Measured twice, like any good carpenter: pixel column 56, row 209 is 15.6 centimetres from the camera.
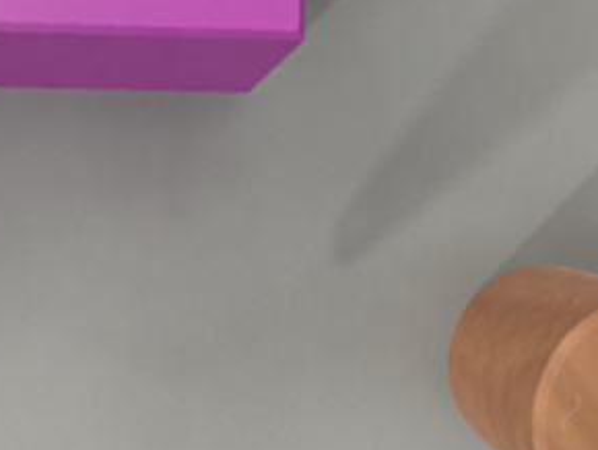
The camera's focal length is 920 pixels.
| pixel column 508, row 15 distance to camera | 16.5 centimetres |
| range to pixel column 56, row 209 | 15.6 centimetres |
